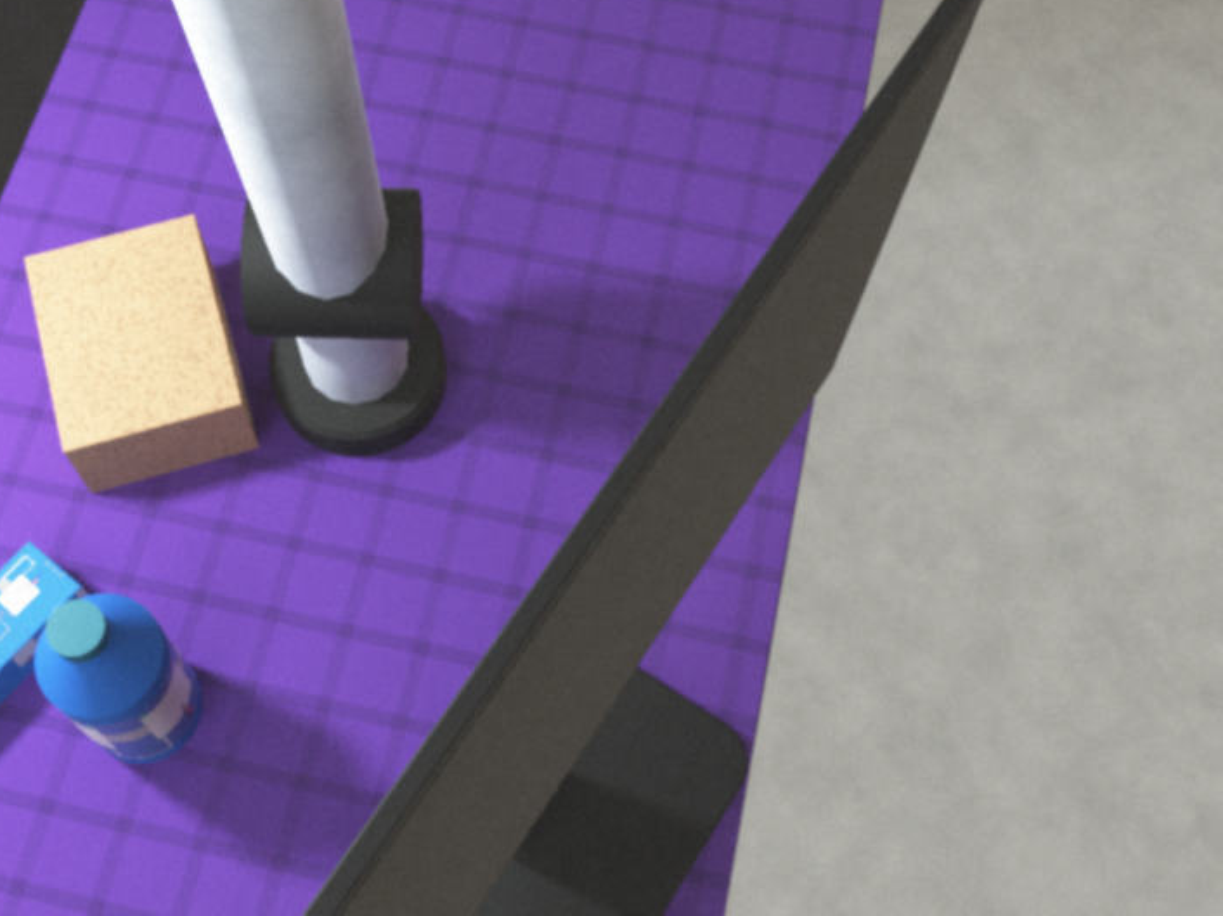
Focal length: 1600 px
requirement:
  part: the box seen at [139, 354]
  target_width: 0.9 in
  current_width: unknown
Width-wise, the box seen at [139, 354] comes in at 4.4 in.
